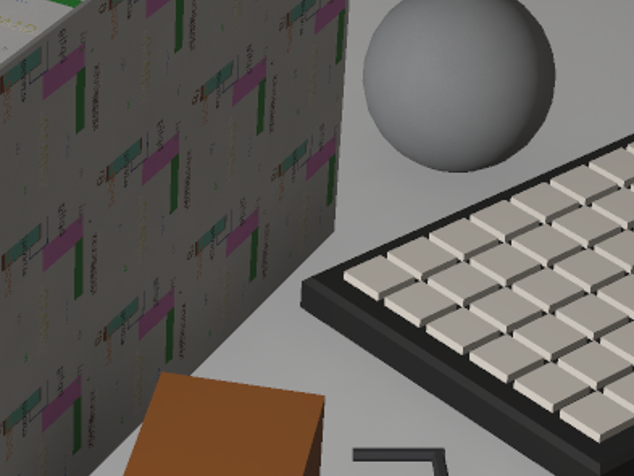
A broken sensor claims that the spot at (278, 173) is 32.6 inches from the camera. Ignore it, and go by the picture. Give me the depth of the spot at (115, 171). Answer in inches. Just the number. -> 30.8
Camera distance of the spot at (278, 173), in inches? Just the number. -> 35.1
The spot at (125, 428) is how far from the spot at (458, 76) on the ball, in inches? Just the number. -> 7.4
